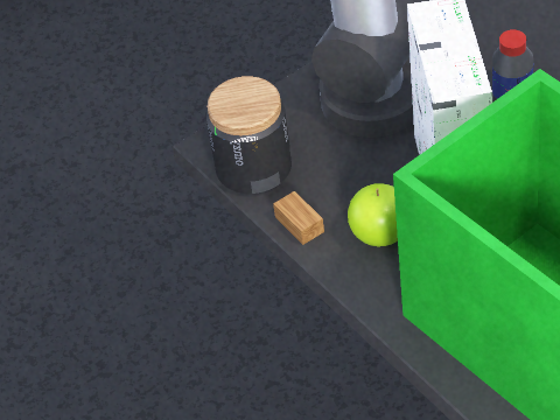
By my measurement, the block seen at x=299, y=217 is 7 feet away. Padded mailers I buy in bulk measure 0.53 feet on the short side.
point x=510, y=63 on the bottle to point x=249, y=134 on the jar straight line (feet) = 1
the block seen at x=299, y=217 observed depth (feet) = 7
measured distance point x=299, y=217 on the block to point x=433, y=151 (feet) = 1
